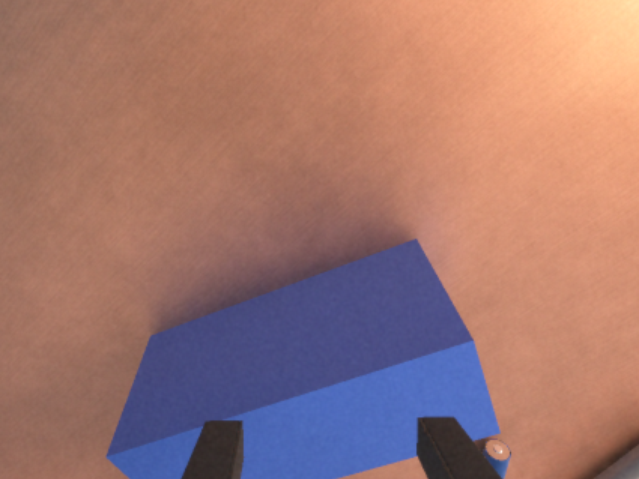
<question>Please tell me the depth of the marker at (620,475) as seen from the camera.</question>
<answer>The marker at (620,475) sits about 28 centimetres away.</answer>
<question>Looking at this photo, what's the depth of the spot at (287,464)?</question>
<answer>About 16.1 centimetres.</answer>
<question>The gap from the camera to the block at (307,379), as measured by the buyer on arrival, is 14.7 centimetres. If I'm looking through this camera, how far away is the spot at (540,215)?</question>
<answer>It's 18.9 centimetres away.</answer>
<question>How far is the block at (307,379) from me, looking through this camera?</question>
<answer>The answer is 14.7 centimetres.</answer>
